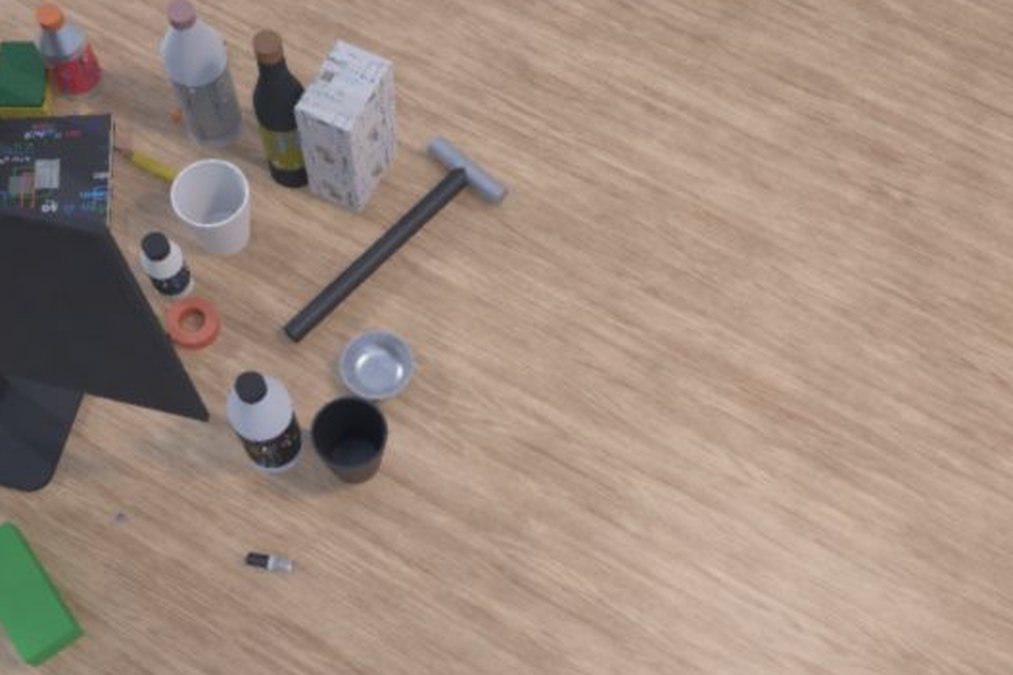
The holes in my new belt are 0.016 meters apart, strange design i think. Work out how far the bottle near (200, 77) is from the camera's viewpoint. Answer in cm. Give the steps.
Actual size ~ 6.7 cm
Opposite edges: (170, 82), (227, 63)
Apparent size = sqrt((227 - 170)**2 + (82 - 63)**2) = 60 px
Focal length ~ 1130 px
Depth = focal length * actual size / apparent size = 1130 * 6.7 / 60 = 126.2 cm
